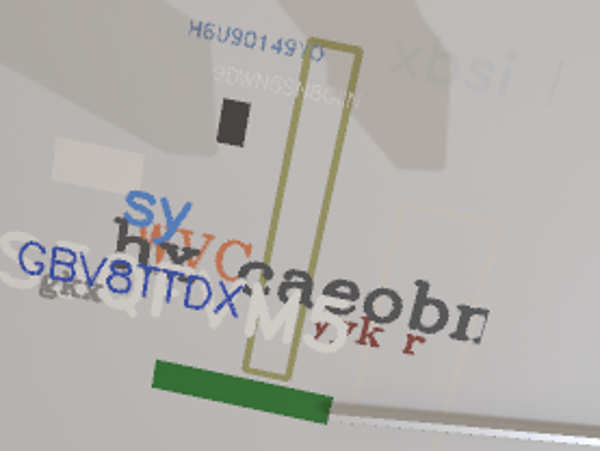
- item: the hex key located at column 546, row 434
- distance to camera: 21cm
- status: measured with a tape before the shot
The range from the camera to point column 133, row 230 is 20cm.
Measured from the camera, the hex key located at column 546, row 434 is 21cm away.
